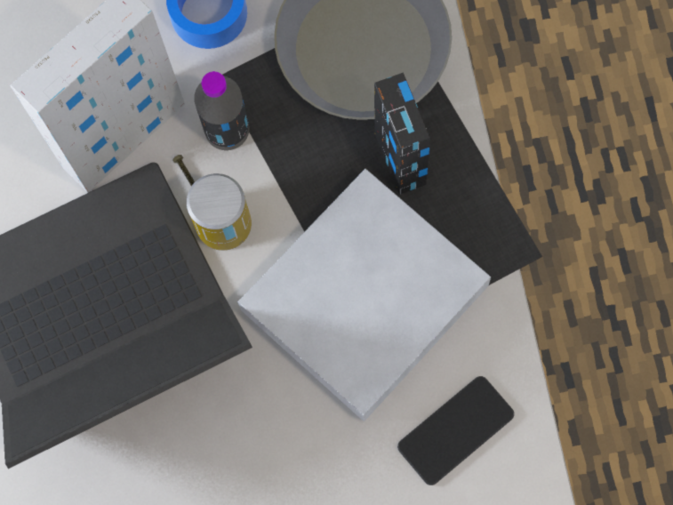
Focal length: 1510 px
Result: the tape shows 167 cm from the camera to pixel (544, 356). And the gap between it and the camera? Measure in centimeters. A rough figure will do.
167 cm
